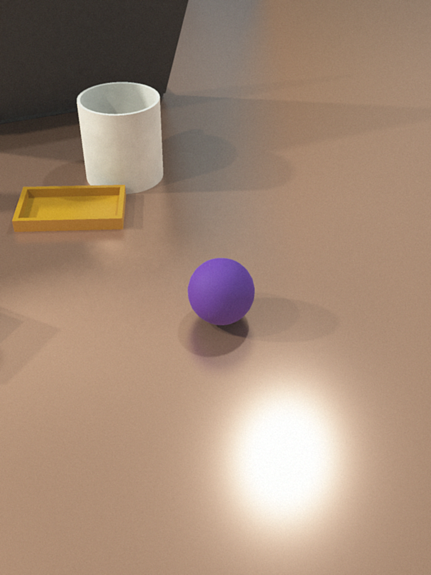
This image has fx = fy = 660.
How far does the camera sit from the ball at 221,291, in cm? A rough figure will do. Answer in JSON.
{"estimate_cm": 53}
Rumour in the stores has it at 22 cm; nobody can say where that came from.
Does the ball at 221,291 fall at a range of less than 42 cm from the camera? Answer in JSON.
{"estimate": false}
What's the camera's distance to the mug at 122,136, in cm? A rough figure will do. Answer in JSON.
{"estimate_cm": 69}
